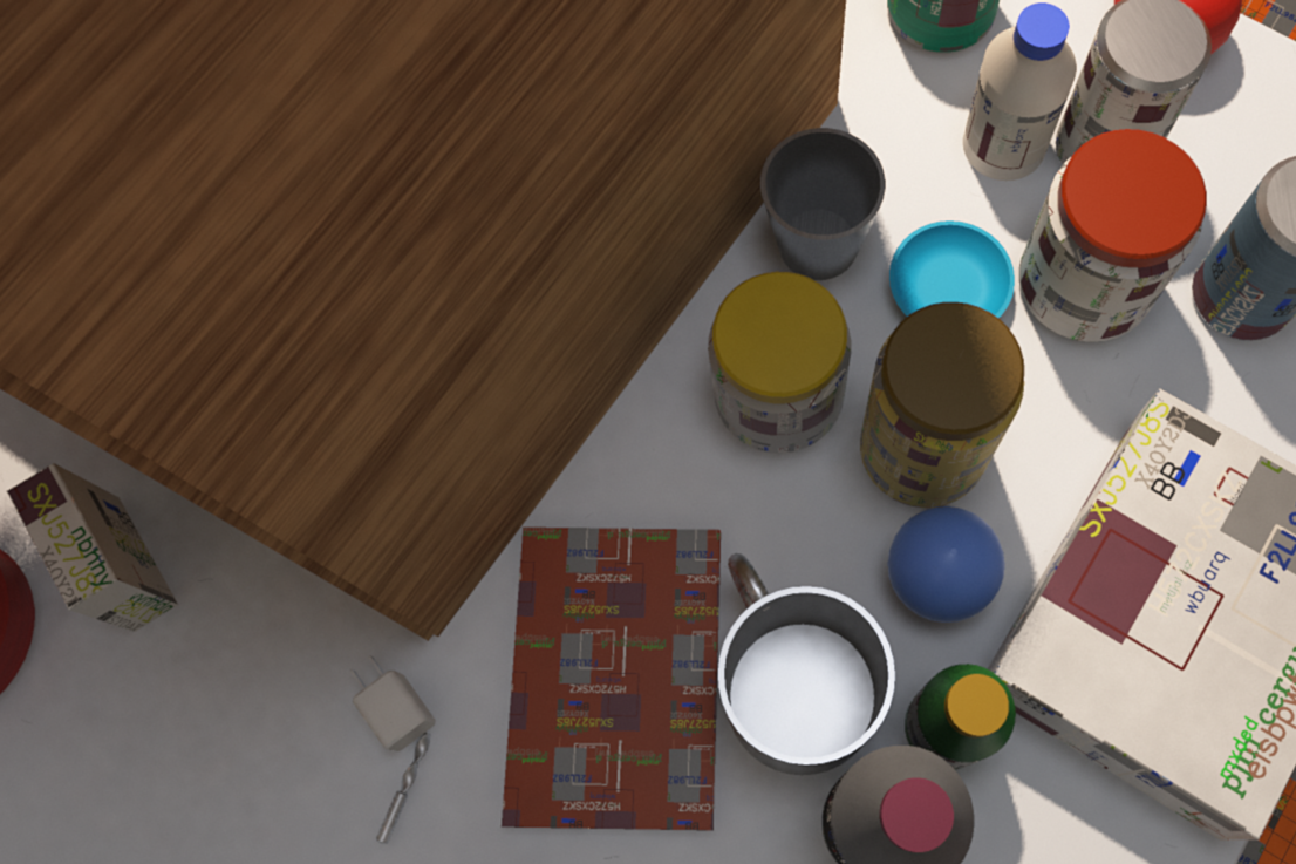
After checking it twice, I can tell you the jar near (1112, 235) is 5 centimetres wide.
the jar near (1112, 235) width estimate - 5 centimetres.
